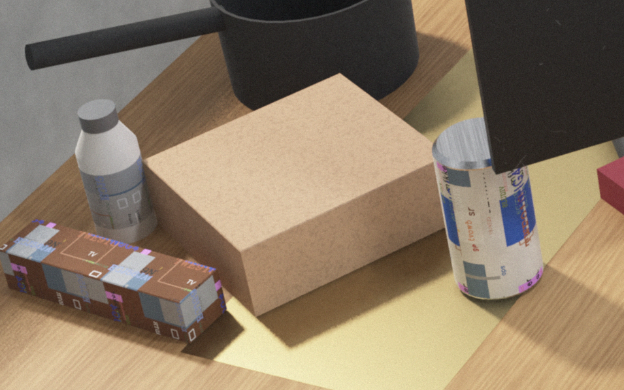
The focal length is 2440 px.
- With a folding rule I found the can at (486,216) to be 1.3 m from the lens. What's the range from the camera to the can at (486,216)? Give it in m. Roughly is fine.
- 1.3 m.
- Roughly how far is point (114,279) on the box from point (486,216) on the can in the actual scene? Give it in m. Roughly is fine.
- About 0.2 m.
